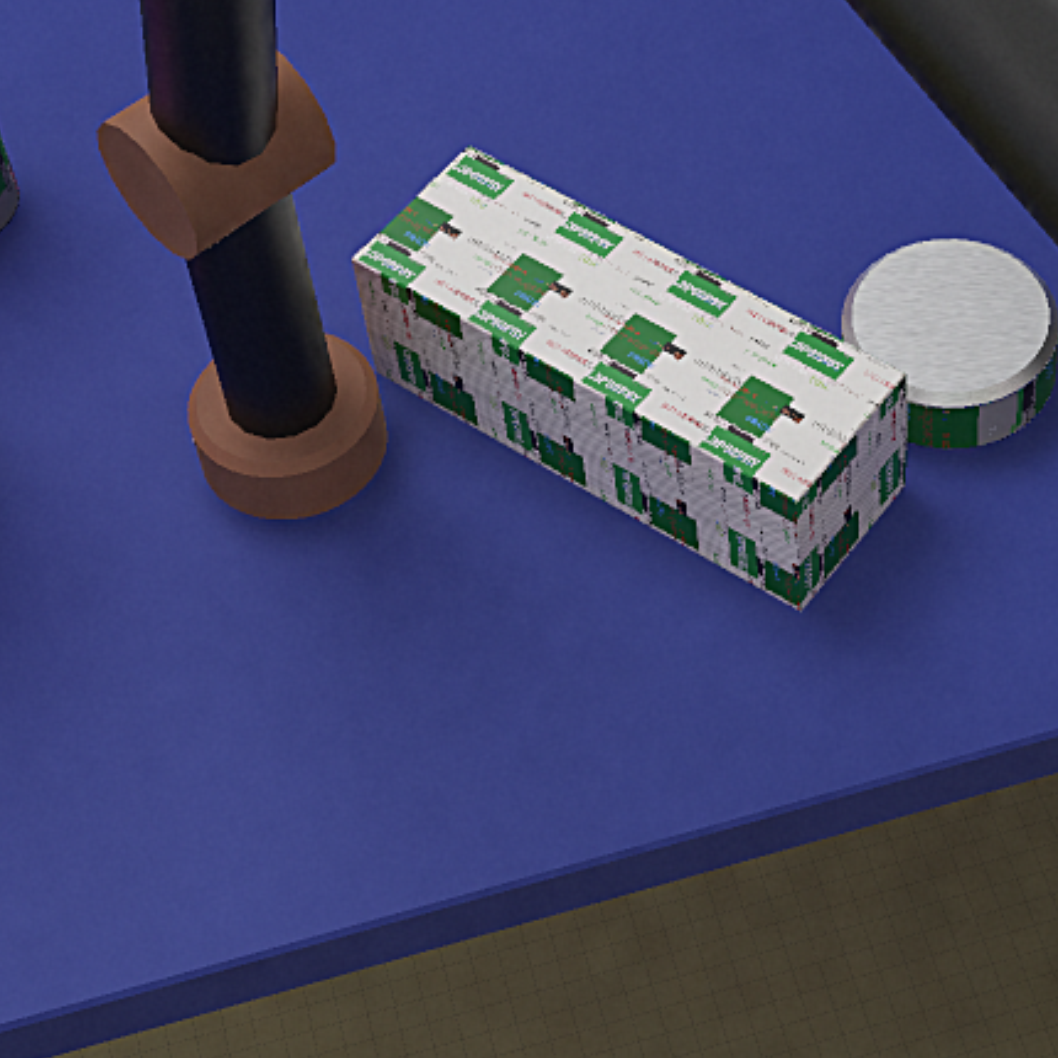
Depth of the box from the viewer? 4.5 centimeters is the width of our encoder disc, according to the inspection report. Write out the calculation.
Physical size ≈ 9.6 cm
Opposite edges: (569, 478), (691, 261)
Size in the image = √((691 − 569)² + (478 − 261)²) = 249 px
Focal length ≈ 2970 px
Distance = focal length × physical size ÷ size in the image = 2970 × 9.6 ÷ 249 = 114.5 cm
